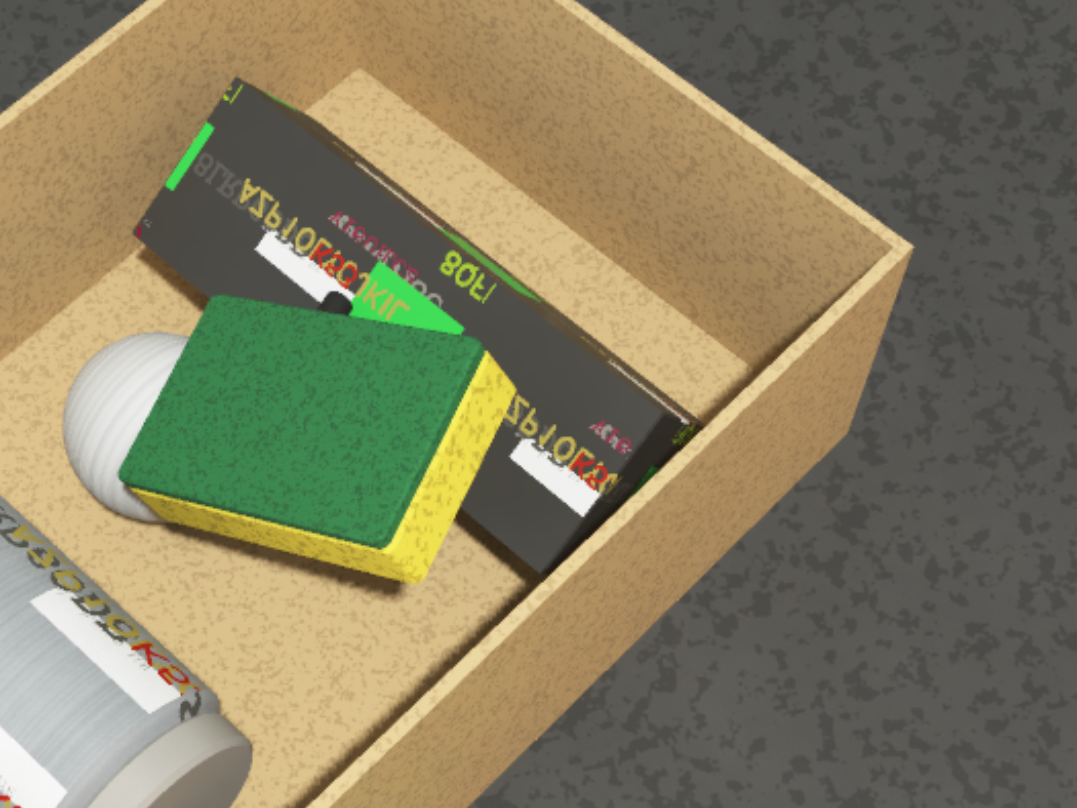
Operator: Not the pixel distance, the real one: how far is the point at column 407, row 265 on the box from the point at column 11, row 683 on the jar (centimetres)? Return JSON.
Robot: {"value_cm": 21.7}
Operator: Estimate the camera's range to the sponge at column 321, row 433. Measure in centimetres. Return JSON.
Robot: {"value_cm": 68.7}
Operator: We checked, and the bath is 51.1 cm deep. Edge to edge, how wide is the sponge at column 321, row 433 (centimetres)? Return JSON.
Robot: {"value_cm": 7.8}
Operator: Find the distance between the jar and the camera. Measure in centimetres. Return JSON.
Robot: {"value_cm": 65.8}
